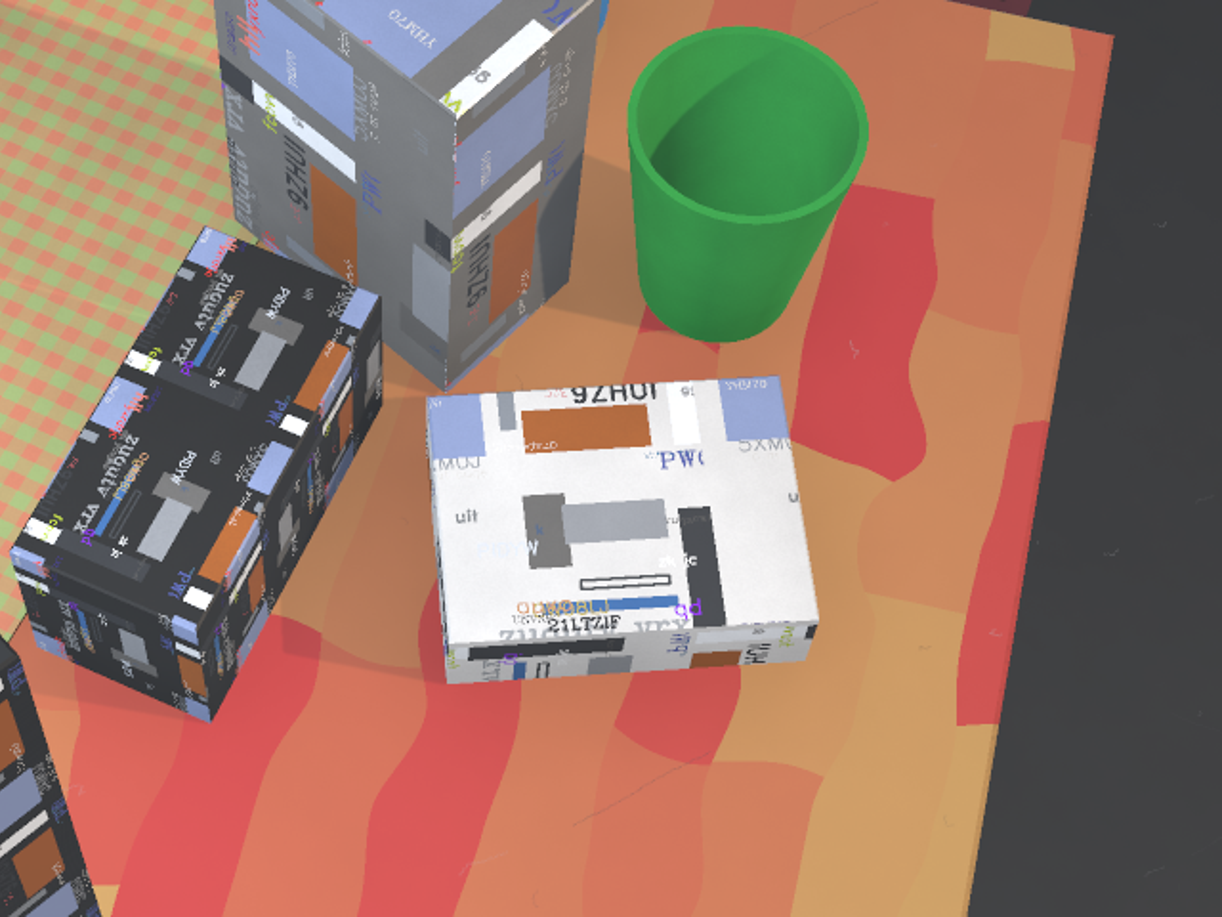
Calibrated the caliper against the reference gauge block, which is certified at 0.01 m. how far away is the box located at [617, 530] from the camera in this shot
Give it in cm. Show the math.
Actual span ~ 11.5 cm
Edge pixels: (434, 540), (800, 516)
Apparent span = sqrt((800 - 434)**2 + (540 - 516)**2) = 367 px
Focal length ~ 2550 px
Distance from the camera = focal length * actual span / apparent span = 2550 * 11.5 / 367 = 79.9 cm
